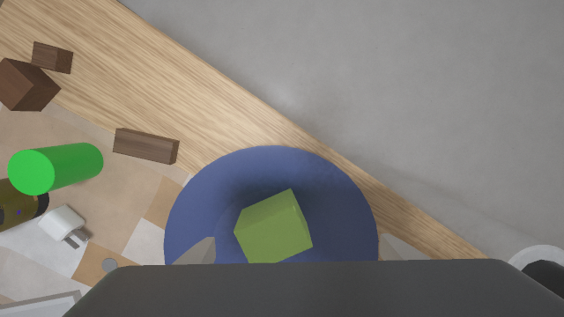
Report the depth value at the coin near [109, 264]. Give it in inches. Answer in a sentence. Relative to the camera, the coin near [109, 264] sits at a depth of 13.2 in.
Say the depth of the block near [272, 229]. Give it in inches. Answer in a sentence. The block near [272, 229] is at a depth of 10.2 in.
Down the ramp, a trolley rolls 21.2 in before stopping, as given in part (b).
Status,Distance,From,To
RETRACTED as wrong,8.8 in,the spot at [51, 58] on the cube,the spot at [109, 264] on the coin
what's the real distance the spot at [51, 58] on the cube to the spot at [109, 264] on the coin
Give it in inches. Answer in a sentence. Going straight from the spot at [51, 58] on the cube to the spot at [109, 264] on the coin covers 9.1 in.
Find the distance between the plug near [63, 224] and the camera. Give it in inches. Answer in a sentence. Seen from the camera, the plug near [63, 224] lies at a depth of 11.8 in.
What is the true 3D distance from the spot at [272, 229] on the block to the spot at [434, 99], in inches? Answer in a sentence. The vector from the spot at [272, 229] on the block to the spot at [434, 99] has a length of 39.7 in.
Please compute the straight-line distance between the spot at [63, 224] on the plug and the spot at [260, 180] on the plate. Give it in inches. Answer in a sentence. In the real scene, the spot at [63, 224] on the plug and the spot at [260, 180] on the plate are separated by 8.4 in, point to point.
